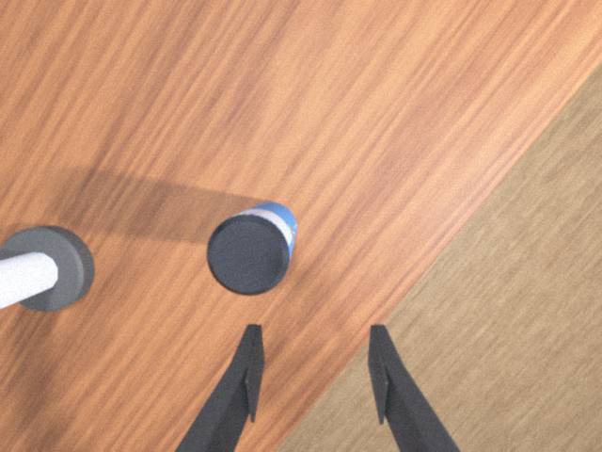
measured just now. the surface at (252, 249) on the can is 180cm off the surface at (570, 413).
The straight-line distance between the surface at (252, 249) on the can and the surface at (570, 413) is 180cm.
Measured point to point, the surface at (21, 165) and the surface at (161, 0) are 27cm apart.
